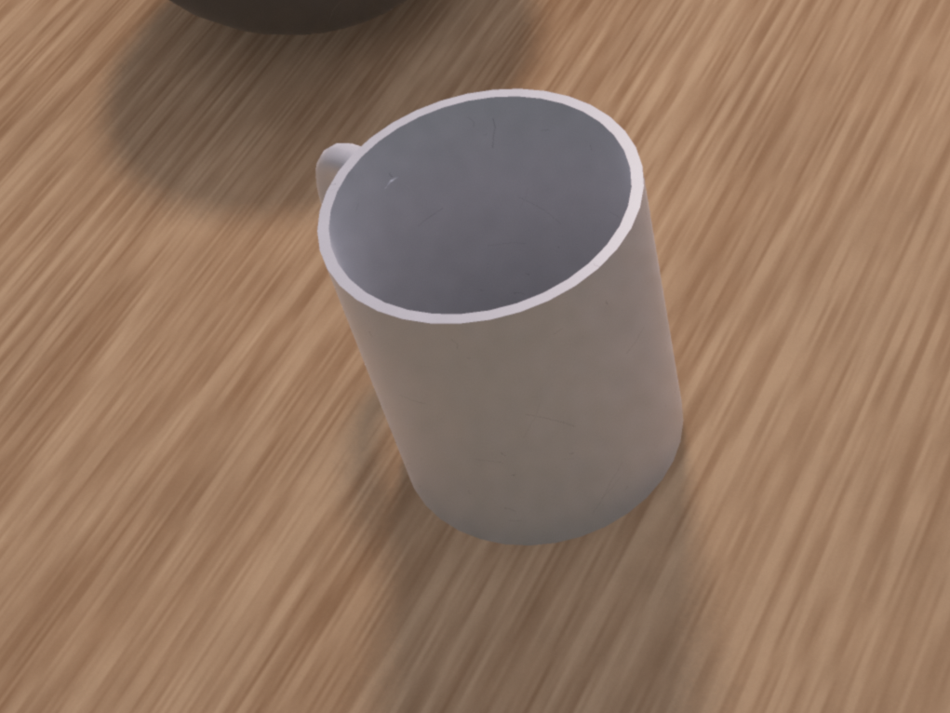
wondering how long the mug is roughly 12.5 cm
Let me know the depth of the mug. roughly 38.7 cm
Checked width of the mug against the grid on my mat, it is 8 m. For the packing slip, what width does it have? It looks closer to 8 cm, so I'd double-check that 8 m.
